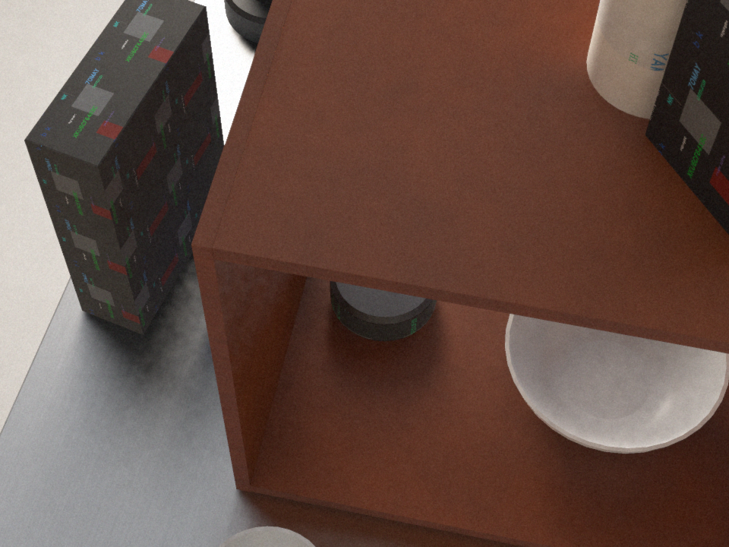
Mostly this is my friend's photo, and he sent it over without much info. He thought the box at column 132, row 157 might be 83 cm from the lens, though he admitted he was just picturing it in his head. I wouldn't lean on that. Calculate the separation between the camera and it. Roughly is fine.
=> 90 cm.
